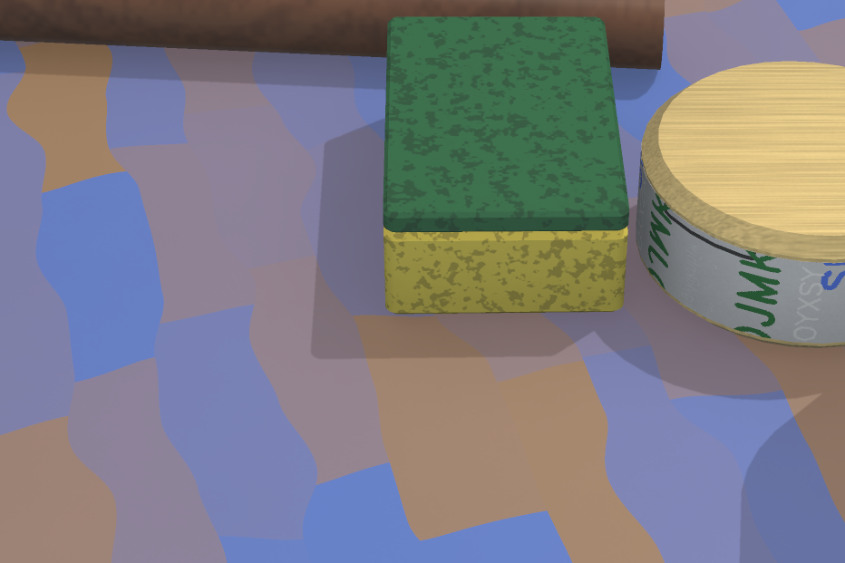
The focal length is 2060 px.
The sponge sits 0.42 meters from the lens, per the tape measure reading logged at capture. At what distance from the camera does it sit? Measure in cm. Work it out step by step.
Depth = 42.0 cm (from the question)
Answer: 42.0 cm
